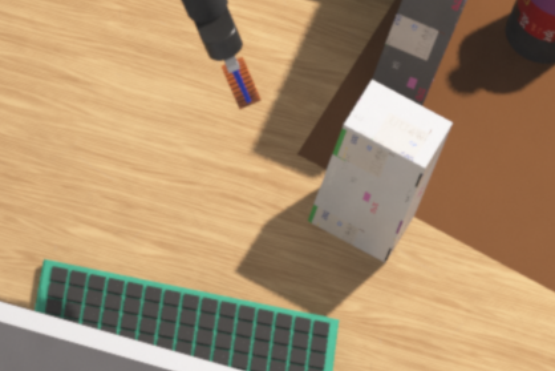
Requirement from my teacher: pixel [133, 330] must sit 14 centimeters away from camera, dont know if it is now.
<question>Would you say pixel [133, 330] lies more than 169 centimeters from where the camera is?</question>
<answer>yes</answer>
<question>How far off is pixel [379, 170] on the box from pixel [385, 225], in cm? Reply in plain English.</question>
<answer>The distance is about 8 centimeters.</answer>
